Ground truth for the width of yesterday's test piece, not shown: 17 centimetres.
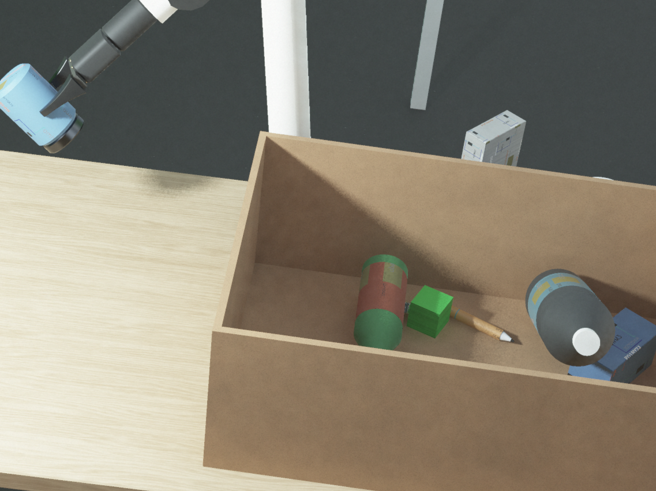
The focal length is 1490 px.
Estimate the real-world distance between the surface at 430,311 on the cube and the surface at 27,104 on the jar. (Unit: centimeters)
60 centimetres.

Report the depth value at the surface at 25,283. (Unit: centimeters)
201 centimetres.

